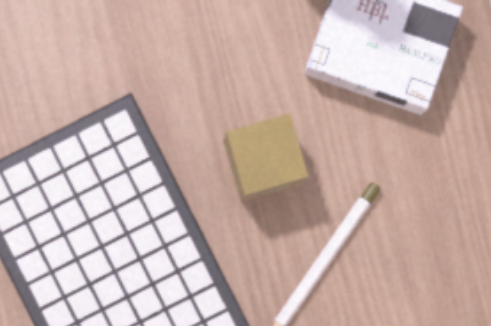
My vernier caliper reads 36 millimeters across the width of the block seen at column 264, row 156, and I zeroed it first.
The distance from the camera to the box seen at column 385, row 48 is 908 millimeters.
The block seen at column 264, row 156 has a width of 36 millimeters.
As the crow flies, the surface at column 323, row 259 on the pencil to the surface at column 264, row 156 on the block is 66 millimeters.
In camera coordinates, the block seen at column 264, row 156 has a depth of 898 millimeters.
